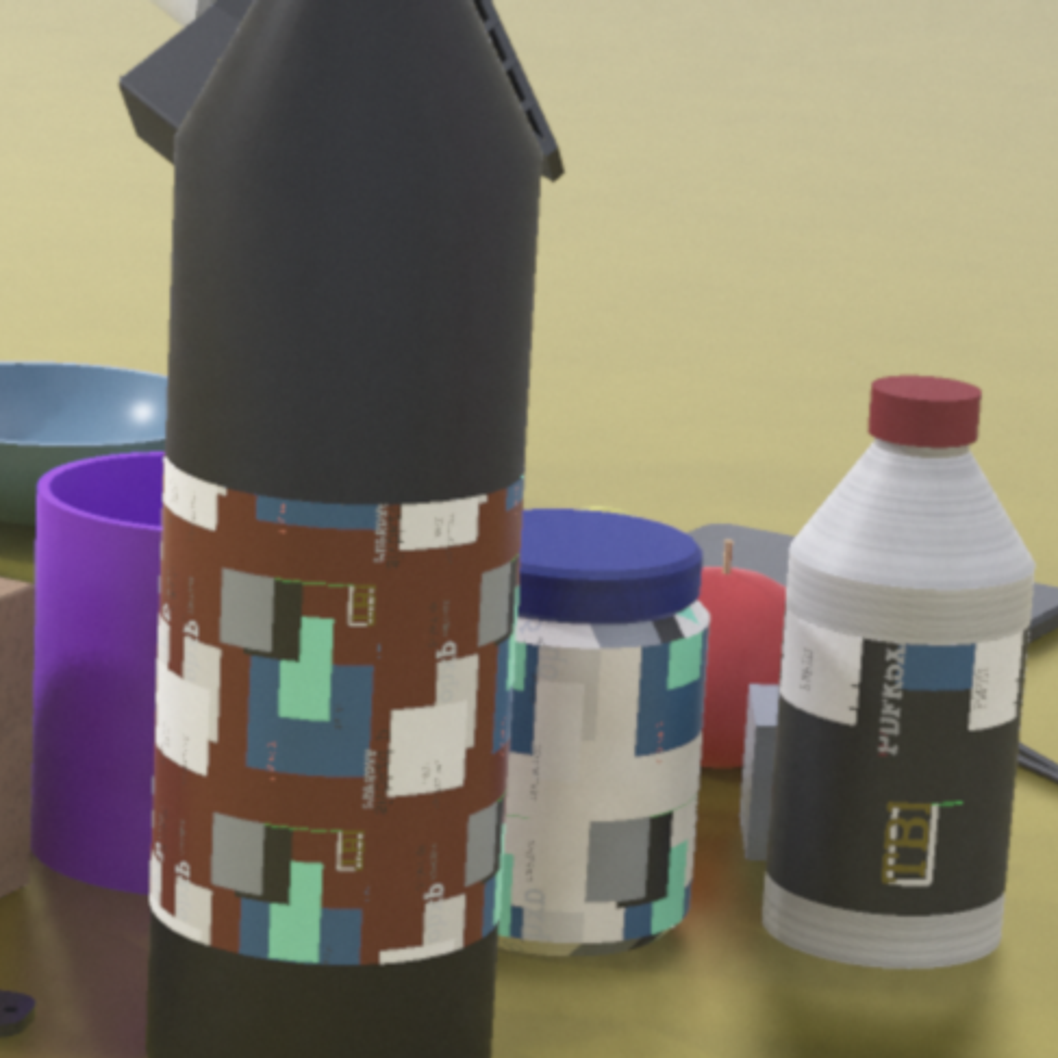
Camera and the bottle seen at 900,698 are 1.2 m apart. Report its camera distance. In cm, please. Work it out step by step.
Depth ≈ 120.0 cm (given)
Answer: 120.0 cm
